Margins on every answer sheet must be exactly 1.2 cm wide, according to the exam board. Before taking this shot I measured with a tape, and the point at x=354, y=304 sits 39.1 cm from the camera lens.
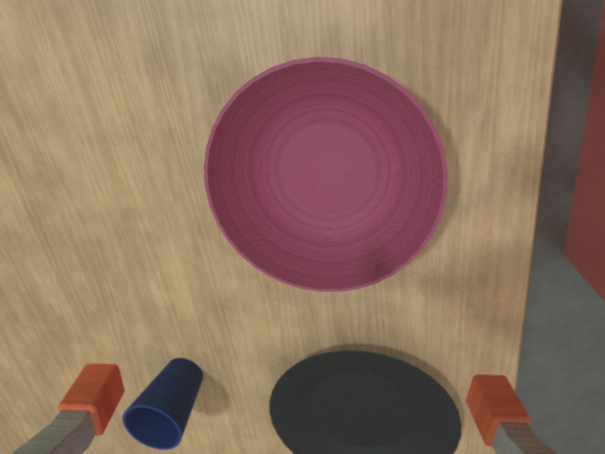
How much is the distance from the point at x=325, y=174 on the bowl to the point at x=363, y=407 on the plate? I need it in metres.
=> 0.281
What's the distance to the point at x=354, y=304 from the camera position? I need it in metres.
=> 0.391
